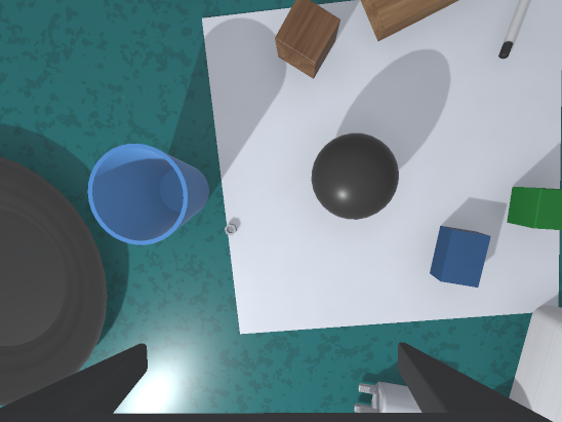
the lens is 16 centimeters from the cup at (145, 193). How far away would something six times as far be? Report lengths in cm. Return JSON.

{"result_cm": 96}

